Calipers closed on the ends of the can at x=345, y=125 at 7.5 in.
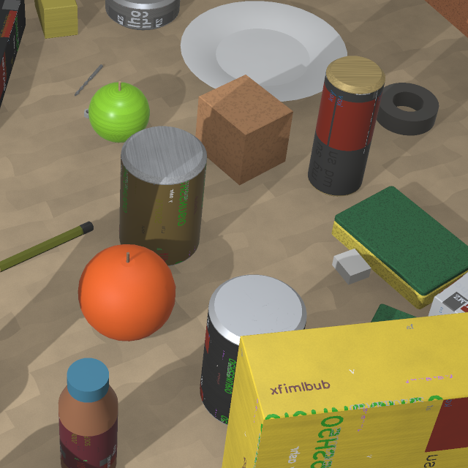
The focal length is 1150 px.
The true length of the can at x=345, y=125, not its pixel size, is 7.5 in.
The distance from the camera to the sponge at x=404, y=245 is 56.3 in.
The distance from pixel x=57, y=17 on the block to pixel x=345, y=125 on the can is 20.5 in.
